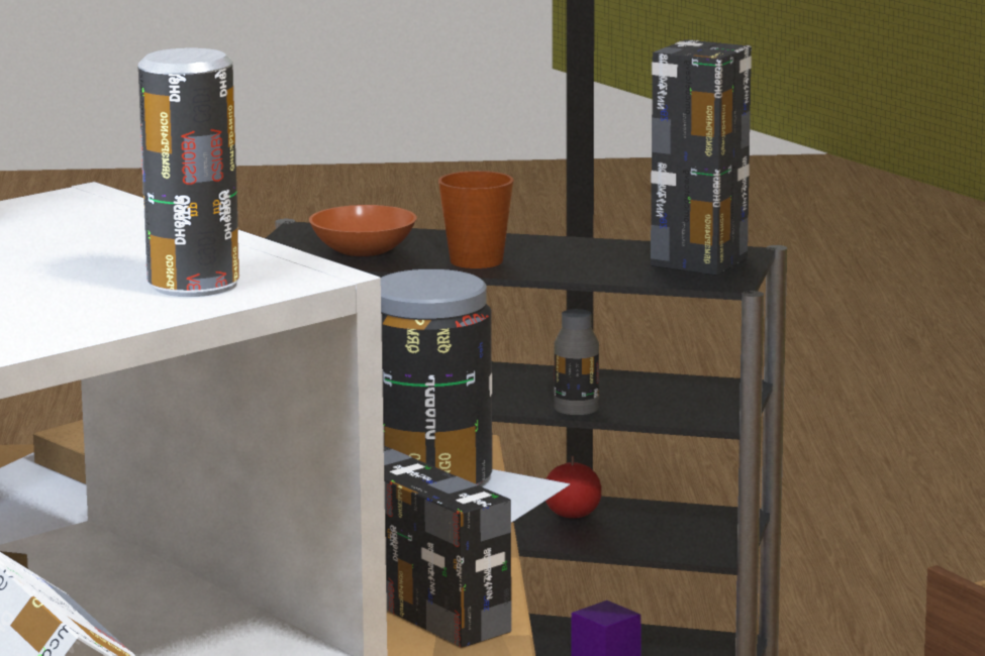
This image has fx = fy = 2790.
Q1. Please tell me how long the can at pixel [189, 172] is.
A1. 0.14 metres.

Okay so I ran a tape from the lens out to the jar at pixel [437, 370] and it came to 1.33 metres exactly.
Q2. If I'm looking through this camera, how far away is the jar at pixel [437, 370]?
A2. 1.33 metres.

